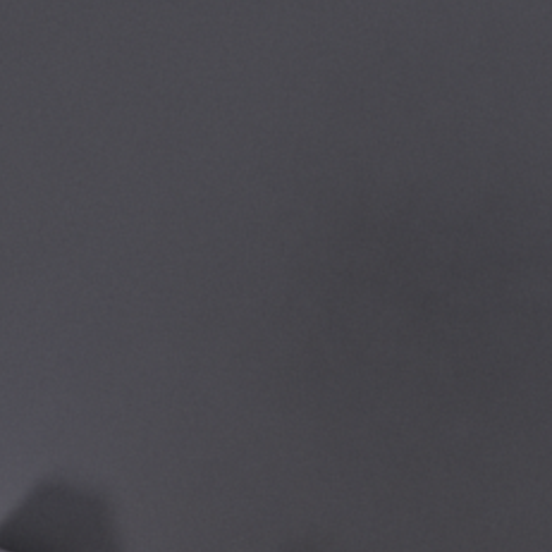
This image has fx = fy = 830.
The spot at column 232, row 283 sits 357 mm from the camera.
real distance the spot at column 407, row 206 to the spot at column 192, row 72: 107 mm
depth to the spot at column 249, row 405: 362 mm
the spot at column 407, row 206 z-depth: 340 mm
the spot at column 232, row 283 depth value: 357 mm
